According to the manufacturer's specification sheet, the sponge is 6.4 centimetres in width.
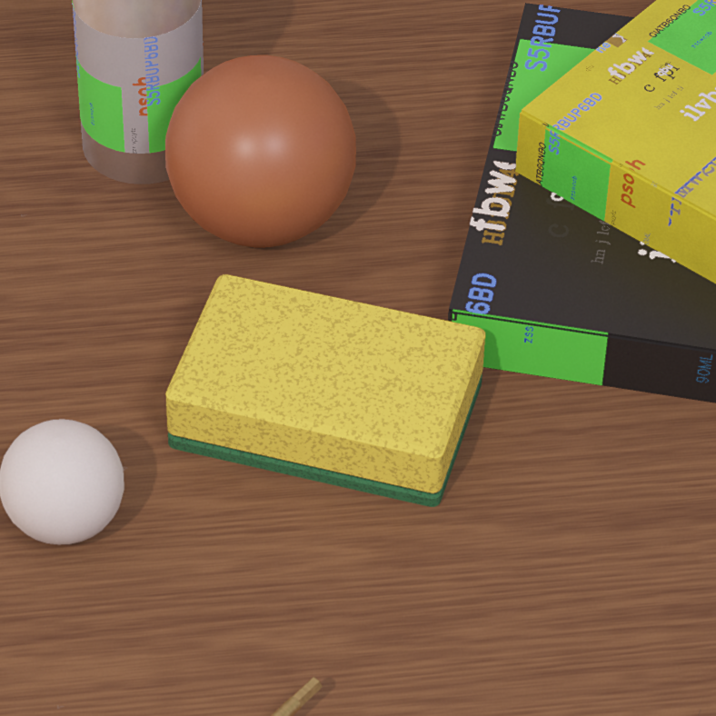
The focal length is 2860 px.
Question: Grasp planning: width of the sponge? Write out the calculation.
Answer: Actual size = 6.4 cm (from the question)
There's nothing to calculate: the width is 6.4 cm.
